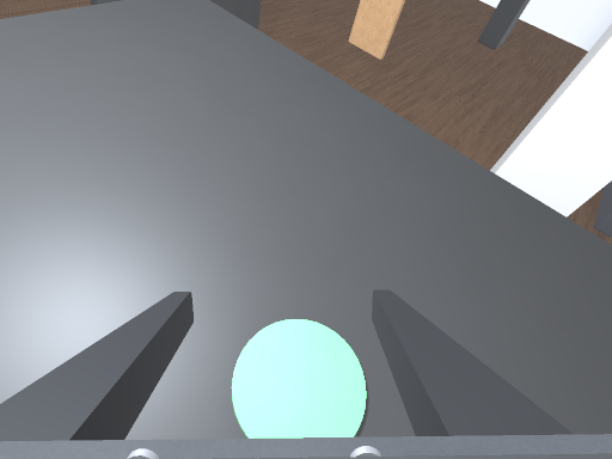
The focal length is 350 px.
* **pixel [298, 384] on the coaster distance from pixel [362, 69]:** 2222 millimetres
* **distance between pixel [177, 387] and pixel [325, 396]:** 92 millimetres
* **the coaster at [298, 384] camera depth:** 223 millimetres
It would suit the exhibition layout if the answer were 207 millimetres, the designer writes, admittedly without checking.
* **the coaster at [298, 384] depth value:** 223 millimetres
